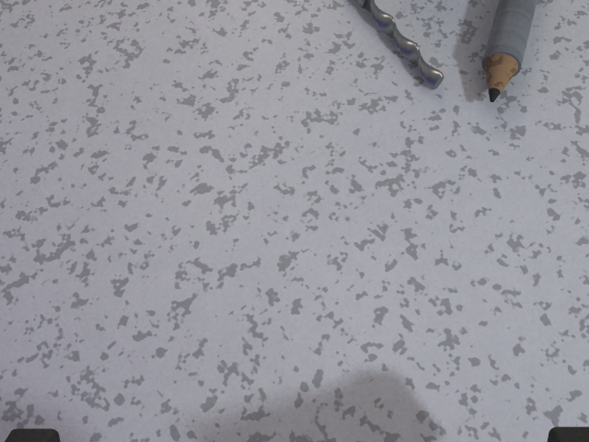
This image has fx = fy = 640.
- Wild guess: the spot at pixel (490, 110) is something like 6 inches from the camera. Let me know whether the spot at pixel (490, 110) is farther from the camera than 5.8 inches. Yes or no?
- Yes.
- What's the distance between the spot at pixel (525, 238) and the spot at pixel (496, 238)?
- Around 0.3 inches.
